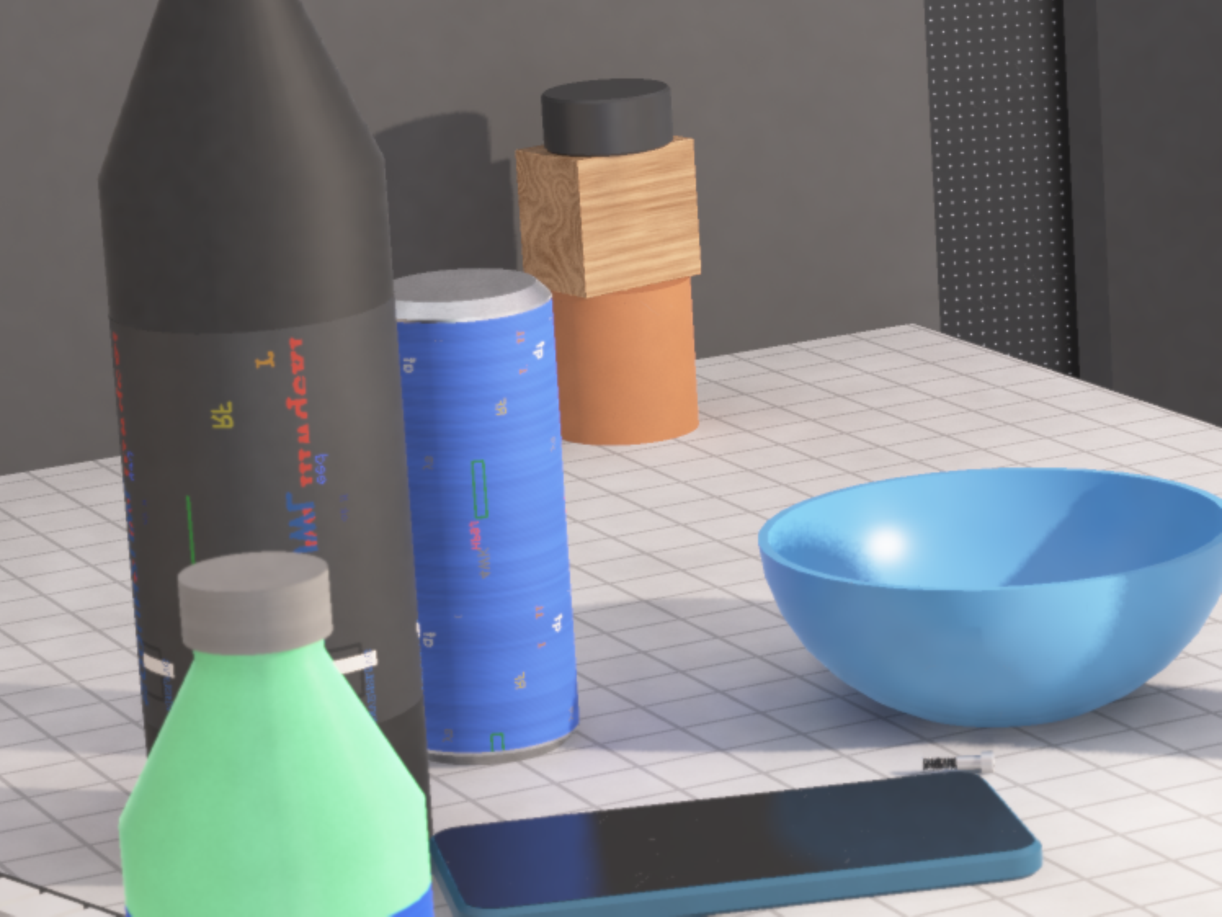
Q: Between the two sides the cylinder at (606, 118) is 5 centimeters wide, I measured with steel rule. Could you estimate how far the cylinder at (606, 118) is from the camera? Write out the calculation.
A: True size = 5.0 cm (your figure)
Endpoints: (543, 117), (672, 117)
Size in pixels = 672 − 543 = 129 px
Focal length ≈ 4980 px
Distance = focal length × true size ÷ size in pixels = 4980 × 5.0 ÷ 129 = 193.0 cm
